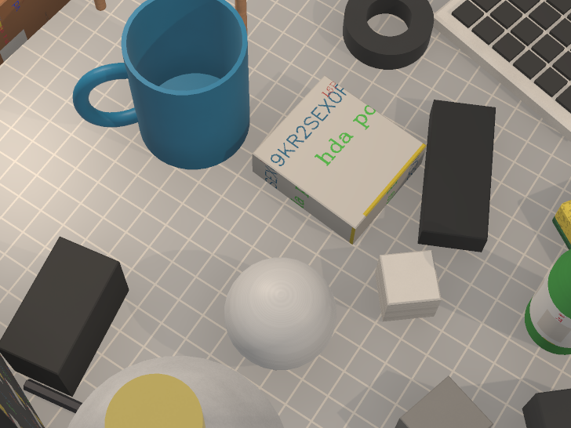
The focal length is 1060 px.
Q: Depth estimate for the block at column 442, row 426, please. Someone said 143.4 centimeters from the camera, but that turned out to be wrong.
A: 60.5 centimeters
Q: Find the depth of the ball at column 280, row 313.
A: 59.6 centimeters
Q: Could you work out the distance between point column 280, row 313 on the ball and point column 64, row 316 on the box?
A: 12.5 centimeters
